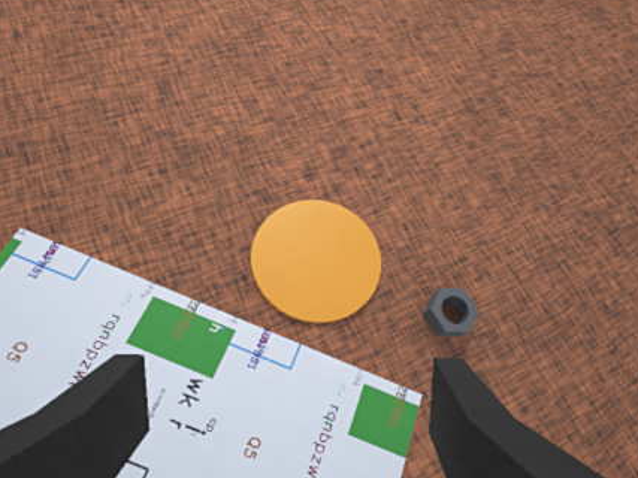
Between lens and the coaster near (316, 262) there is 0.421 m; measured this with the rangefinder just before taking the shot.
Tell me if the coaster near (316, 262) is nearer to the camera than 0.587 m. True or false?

true

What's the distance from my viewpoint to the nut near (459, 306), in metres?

approximately 0.42 m

